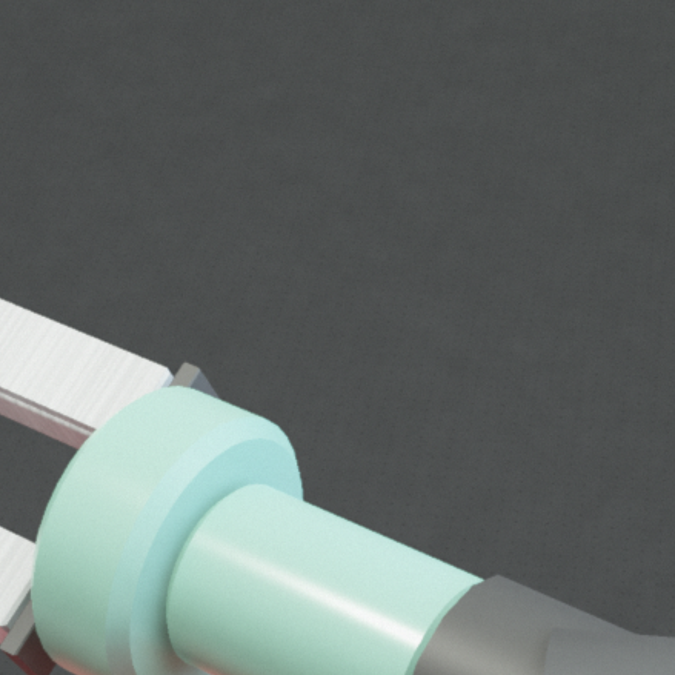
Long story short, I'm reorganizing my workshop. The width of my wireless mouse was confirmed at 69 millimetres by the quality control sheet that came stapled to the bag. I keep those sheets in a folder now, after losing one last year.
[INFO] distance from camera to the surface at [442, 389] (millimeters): 2596
